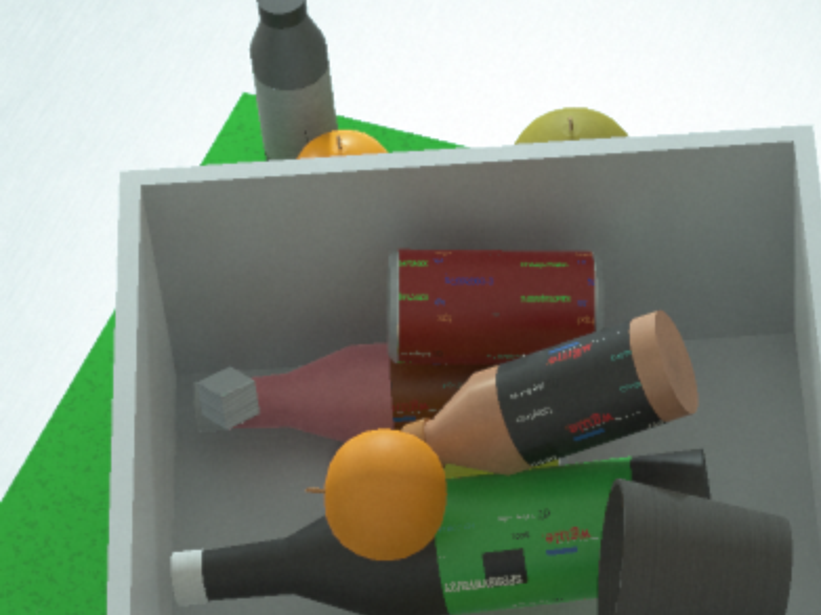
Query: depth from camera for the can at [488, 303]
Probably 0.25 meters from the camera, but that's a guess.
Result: 2.3 meters from the camera.
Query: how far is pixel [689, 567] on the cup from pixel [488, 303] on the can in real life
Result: They're about 0.25 meters apart.
